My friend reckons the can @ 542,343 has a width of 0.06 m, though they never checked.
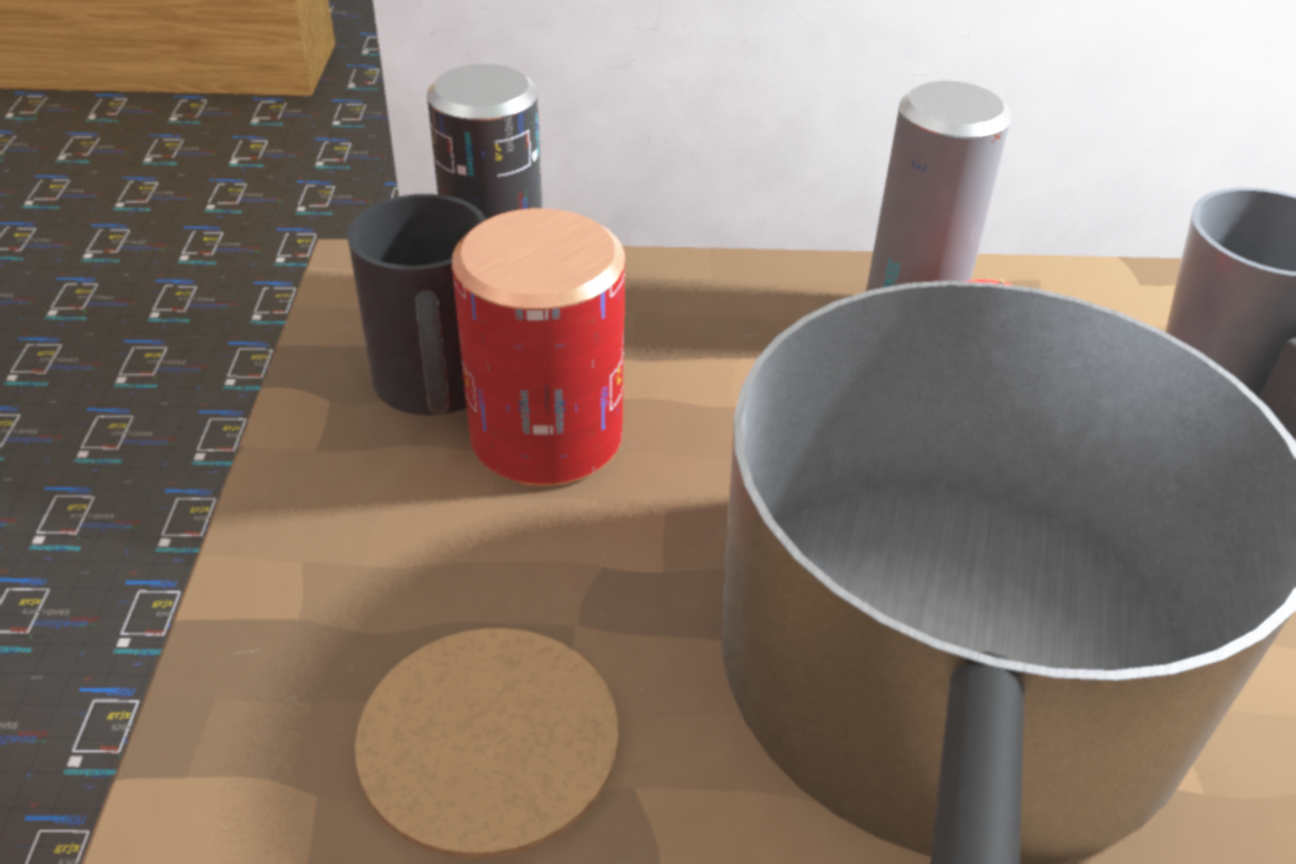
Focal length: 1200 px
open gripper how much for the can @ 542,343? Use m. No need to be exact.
0.07
